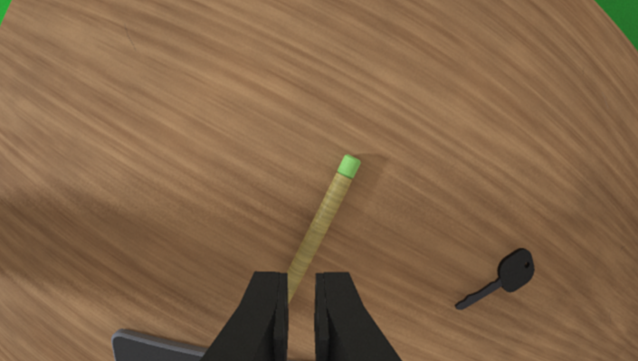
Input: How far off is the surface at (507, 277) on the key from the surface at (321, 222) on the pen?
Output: Roughly 0.116 metres
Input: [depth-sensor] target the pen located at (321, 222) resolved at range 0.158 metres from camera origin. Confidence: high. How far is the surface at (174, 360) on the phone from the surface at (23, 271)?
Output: Roughly 0.13 metres
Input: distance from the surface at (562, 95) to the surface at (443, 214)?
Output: Roughly 0.106 metres
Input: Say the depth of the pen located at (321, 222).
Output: 0.158 metres
